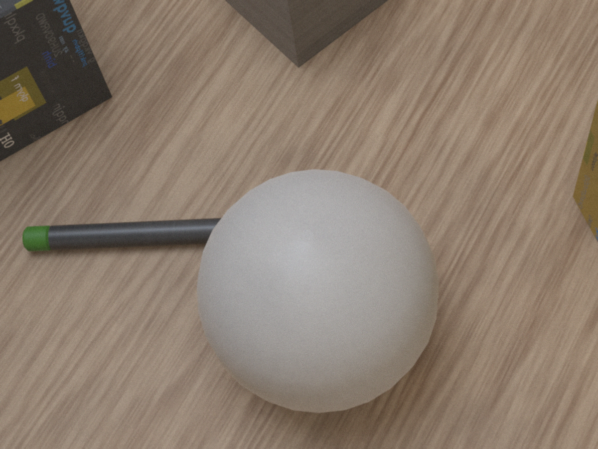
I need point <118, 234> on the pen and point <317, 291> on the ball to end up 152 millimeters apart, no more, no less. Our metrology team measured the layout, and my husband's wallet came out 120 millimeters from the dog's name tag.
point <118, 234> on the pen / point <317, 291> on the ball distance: 107 millimeters
